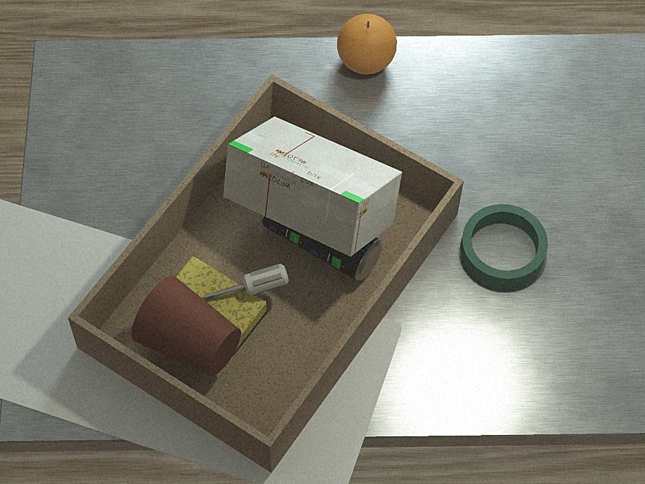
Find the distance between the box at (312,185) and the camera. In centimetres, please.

Estimated at 154 centimeters.

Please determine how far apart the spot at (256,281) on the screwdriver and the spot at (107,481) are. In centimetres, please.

Looks like 95 centimeters.

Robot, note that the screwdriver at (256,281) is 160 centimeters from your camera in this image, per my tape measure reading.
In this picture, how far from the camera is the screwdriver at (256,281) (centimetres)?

160 centimeters.

